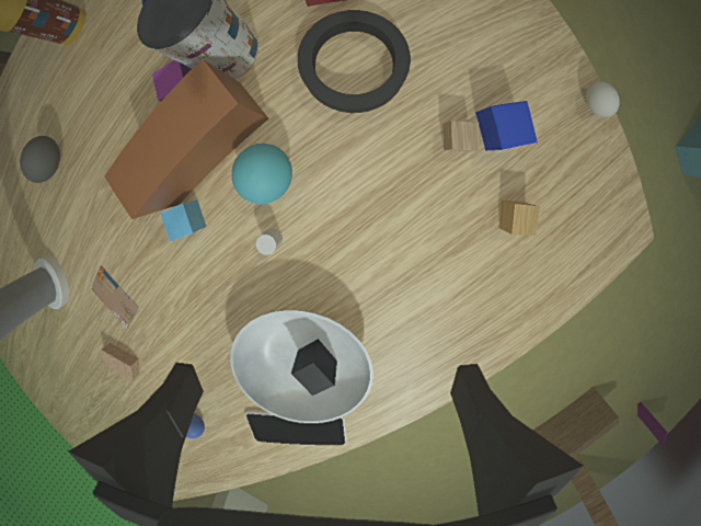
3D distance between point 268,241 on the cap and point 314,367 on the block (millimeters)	136
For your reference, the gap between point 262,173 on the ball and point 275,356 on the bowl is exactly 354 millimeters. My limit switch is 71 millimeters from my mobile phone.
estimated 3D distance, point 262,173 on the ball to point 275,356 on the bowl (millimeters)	354
